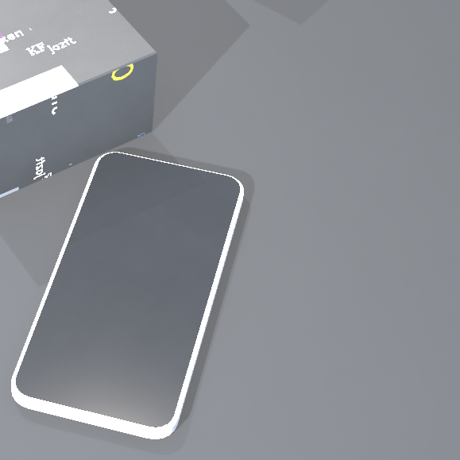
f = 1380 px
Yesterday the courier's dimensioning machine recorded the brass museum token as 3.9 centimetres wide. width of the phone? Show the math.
Distance from the camera: about 64.3 cm
Opposite edges: (53, 270), (208, 315)
Apparent span = sqrt((208 - 53)^2 + (315 - 270)^2) = 161 px
Physical span = distance from the camera * apparent span / focal length = 64.3 * 161 / 1380 = 7.5 cm
